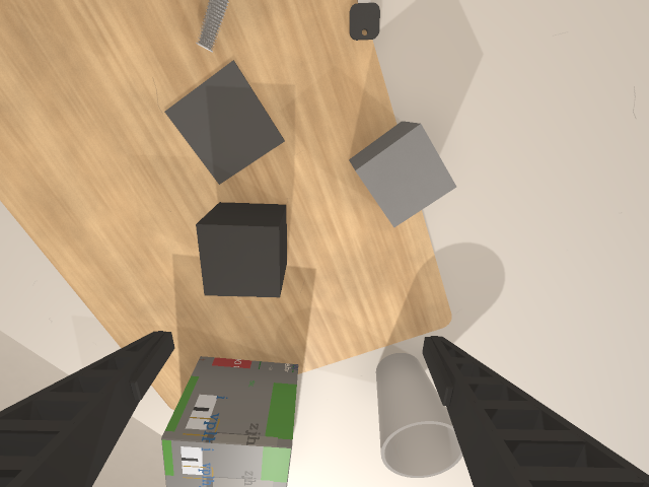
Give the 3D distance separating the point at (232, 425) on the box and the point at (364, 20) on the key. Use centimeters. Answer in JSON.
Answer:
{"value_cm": 32.3}
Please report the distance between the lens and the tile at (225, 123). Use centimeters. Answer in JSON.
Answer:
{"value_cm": 24.2}
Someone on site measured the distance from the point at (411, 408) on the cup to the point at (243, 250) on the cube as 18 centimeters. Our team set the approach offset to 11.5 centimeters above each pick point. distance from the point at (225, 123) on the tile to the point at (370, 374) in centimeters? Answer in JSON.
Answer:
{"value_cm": 27.2}
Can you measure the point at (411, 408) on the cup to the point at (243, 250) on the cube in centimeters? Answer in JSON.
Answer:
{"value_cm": 18}
